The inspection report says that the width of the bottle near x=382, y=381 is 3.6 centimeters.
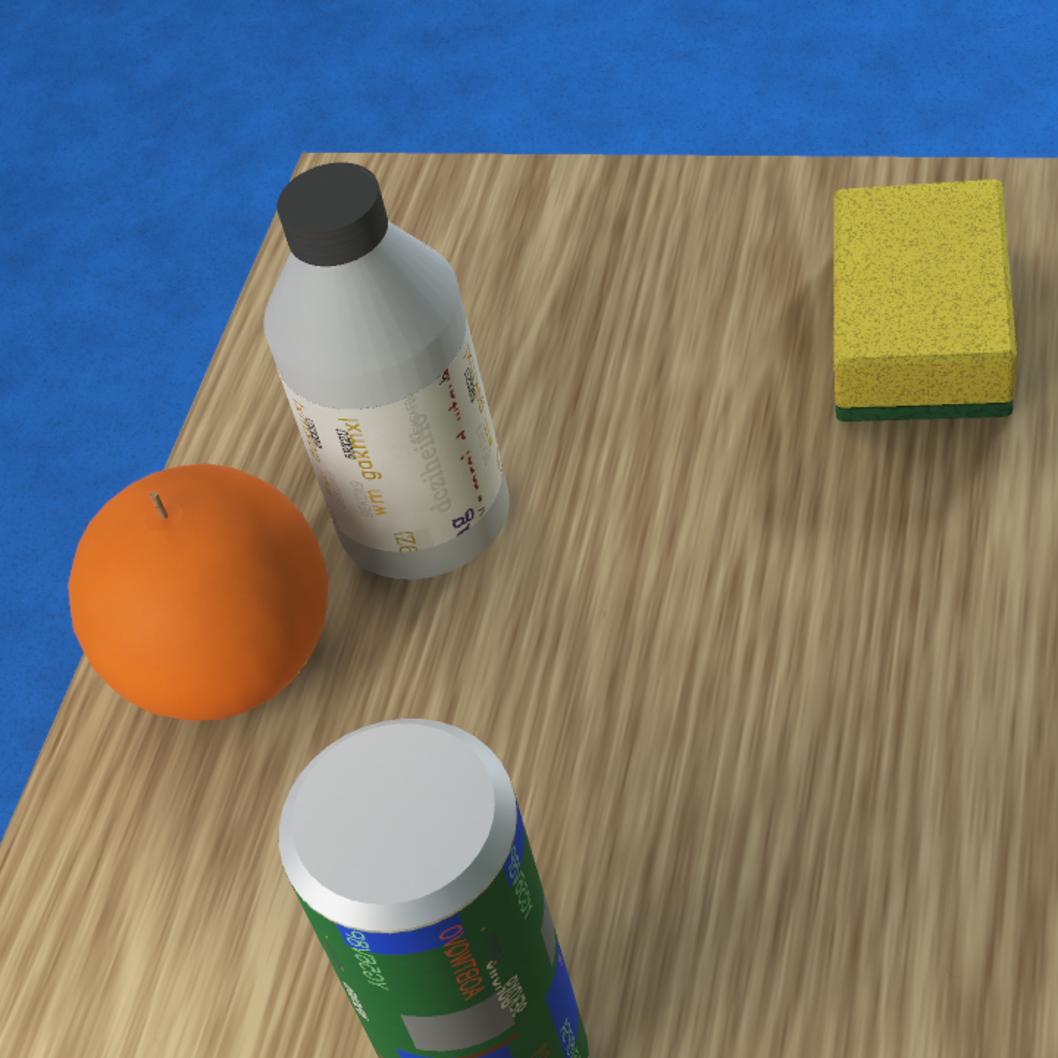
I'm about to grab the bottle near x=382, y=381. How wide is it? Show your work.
True span ≈ 3.6 cm (from the question)
Answer: 3.6 cm
